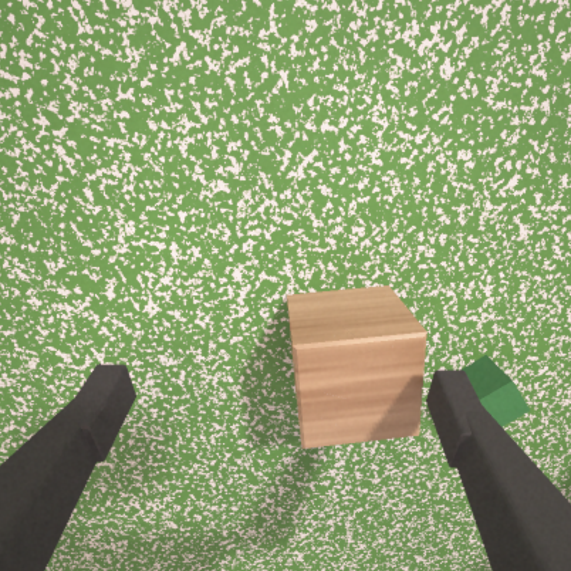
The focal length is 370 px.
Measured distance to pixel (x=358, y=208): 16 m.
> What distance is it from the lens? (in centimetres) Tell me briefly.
16 m can't be right. It looks like about 15.8 cm.
